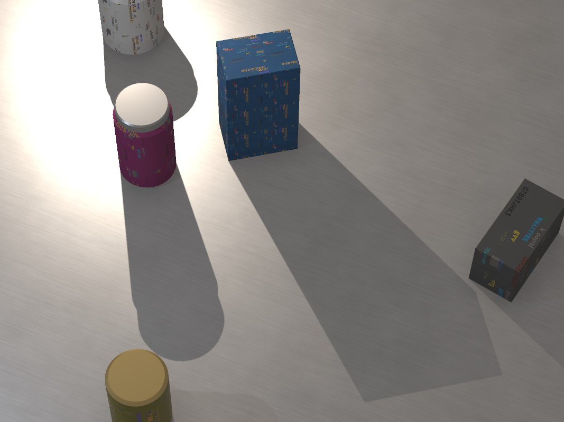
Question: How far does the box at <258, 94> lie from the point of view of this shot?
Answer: 2.08 meters

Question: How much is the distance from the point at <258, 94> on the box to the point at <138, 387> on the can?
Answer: 0.42 meters

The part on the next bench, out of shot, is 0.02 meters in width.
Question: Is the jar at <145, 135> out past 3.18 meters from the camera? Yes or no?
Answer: no

